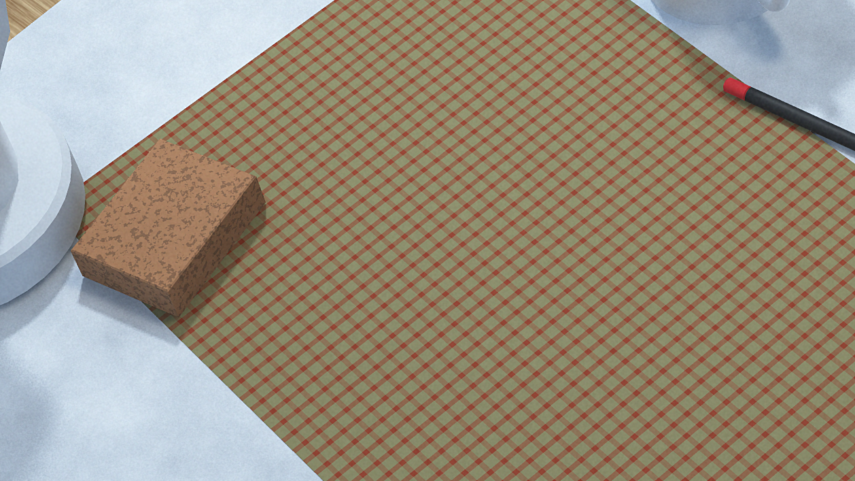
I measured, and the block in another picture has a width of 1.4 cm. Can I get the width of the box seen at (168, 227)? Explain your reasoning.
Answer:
Distance ≈ 132.8 cm
Edge pixels: (119, 188), (218, 263)
Apparent size = √((218 − 119)² + (263 − 188)²) = 124 px
Focal length ≈ 2480 px
True size = distance × apparent size ÷ focal length = 132.8 × 124 ÷ 2480 = 6.6 cm
